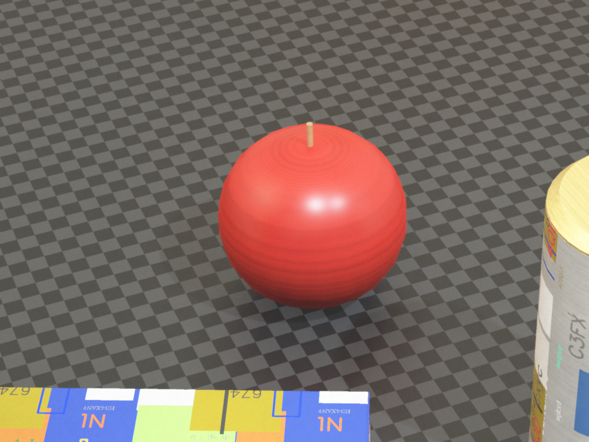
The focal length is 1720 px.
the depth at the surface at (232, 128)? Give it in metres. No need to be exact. It's about 0.82m away.
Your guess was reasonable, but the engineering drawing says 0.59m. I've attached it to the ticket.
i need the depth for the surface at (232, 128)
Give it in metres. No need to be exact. The camera is 0.59m from the surface at (232, 128).
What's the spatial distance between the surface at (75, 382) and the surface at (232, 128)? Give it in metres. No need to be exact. It comes to 0.13m.
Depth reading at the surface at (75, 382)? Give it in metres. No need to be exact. 0.49m.
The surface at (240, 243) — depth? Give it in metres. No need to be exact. The depth is 0.49m.
